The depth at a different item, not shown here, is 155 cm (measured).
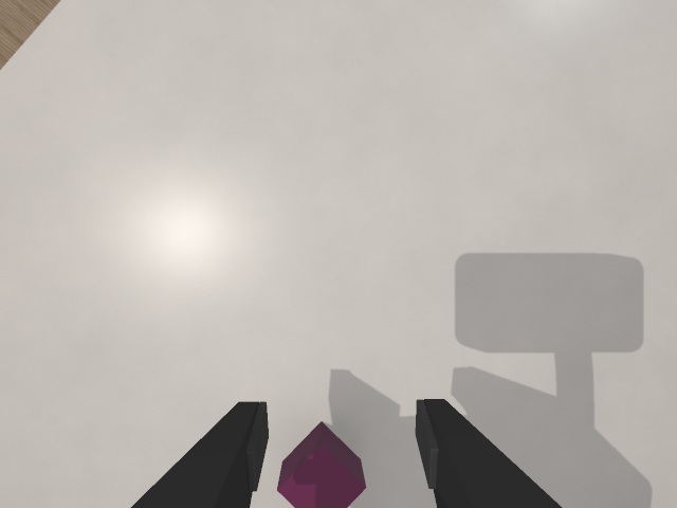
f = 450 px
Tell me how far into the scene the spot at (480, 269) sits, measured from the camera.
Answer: 24.7 cm.
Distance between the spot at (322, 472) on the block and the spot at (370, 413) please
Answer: 4.4 cm.
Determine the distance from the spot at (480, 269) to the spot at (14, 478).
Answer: 27.3 cm.
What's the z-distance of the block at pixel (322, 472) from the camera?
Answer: 21.2 cm.
